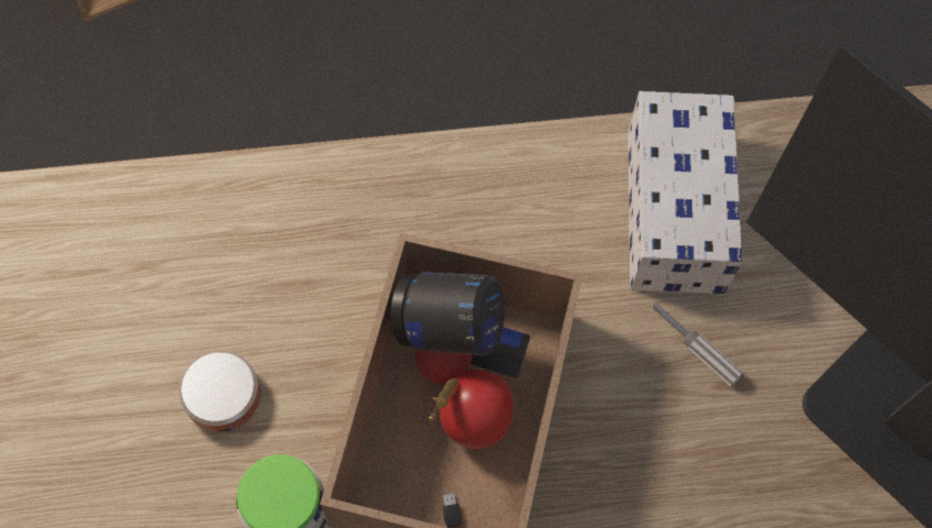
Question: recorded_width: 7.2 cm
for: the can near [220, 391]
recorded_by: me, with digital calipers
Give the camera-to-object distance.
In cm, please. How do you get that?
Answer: Real size = 7.2 cm, as given
Edge pixels: (185, 409), (255, 374)
Size in pixels = √((255 − 185)² + (409 − 374)²) = 78 px
Focal length ≈ 1200 px
Distance from the camera = focal length × real size / size in pixels = 1200 × 7.2 / 78 = 110.8 cm
